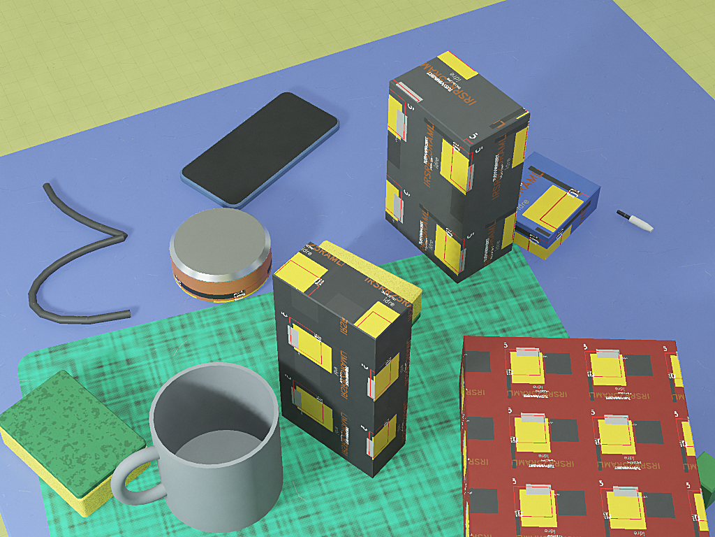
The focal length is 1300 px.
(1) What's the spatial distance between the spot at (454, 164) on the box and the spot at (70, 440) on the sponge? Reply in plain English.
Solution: From the spot at (454, 164) on the box to the spot at (70, 440) on the sponge it is 35.9 cm.
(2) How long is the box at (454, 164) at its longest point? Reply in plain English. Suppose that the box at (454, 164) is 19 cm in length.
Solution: The overall length of the box at (454, 164) works out to 19 cm.
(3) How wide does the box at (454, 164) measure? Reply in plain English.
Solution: Edge to edge, the box at (454, 164) spans 12.1 cm.
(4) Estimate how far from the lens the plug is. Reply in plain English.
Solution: The range from the camera to the plug is 117.2 cm.
